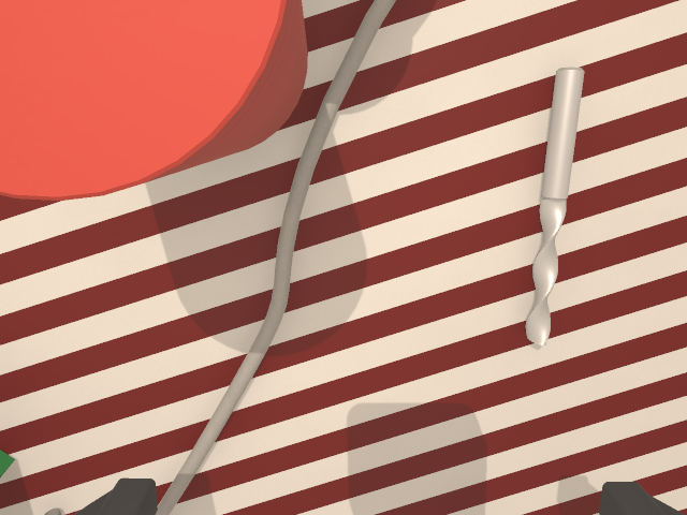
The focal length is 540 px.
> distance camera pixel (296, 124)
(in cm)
13
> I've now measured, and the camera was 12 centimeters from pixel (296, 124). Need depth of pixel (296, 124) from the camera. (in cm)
12
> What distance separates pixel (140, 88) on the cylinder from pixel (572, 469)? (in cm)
15
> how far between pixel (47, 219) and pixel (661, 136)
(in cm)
14
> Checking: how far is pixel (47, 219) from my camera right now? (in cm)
12
